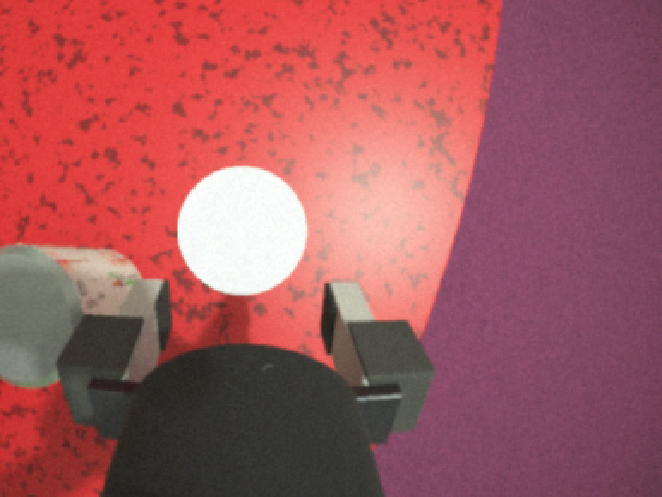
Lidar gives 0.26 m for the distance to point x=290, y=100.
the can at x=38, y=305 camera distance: 0.129 m
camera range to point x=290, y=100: 0.26 m
